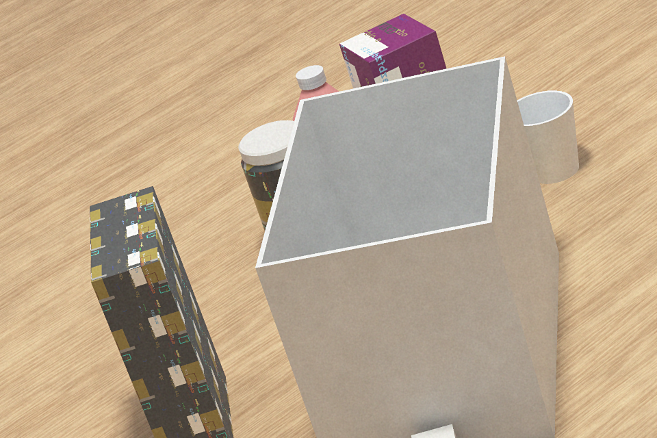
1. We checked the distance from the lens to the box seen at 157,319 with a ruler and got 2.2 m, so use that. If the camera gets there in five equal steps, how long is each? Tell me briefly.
That comes to 0.44 m.
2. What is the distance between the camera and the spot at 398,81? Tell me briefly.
Depth: 2.38 m.
